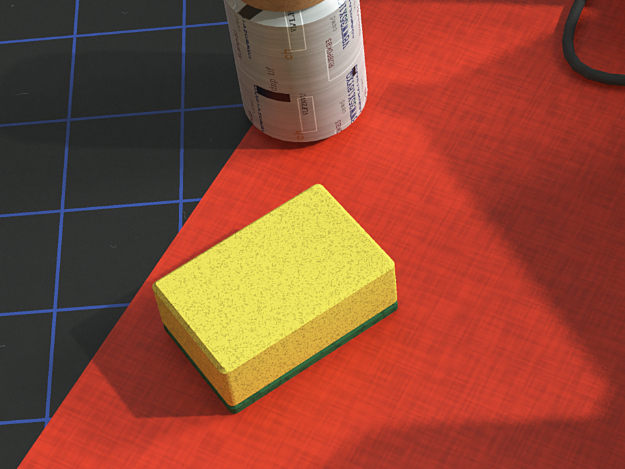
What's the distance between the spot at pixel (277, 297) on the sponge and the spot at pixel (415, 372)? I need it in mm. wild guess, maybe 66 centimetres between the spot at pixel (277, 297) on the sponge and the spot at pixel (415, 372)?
72 mm.
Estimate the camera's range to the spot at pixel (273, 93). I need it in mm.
775 mm.
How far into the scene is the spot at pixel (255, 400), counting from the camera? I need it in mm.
719 mm.
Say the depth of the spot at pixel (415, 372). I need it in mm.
723 mm.
